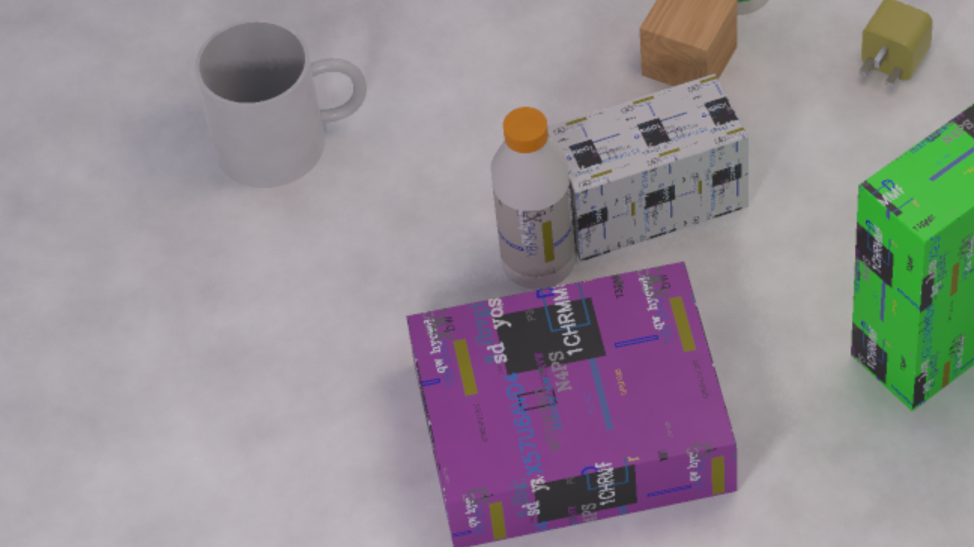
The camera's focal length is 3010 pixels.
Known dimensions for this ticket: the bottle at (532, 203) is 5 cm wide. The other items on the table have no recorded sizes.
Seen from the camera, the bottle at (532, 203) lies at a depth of 200 cm.
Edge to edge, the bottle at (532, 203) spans 5 cm.
